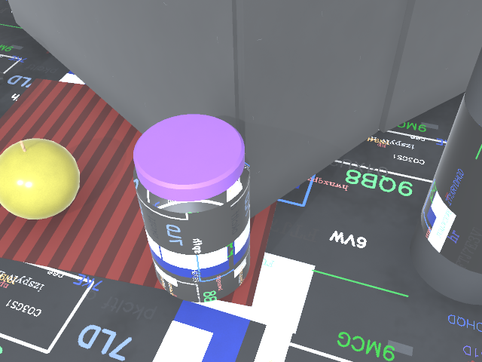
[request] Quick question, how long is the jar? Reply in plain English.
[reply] It comes to about 5.6 inches.
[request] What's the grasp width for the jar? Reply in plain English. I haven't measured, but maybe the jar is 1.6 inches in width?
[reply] Roughly 2.9 inches.
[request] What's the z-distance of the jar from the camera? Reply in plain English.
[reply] Estimated at 12.3 inches.
